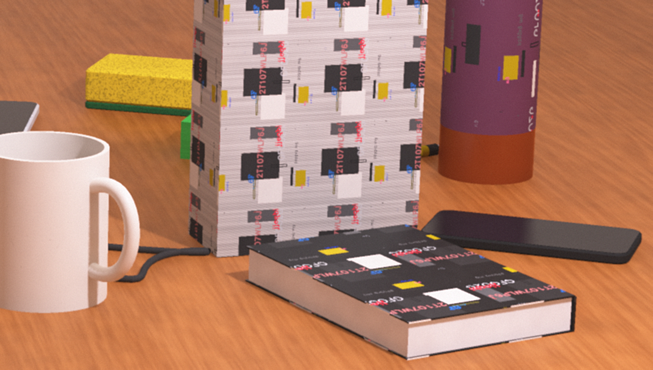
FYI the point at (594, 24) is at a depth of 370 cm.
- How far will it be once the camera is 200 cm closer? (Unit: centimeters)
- 170 cm
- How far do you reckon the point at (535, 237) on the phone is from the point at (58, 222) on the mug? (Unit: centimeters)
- 50 cm
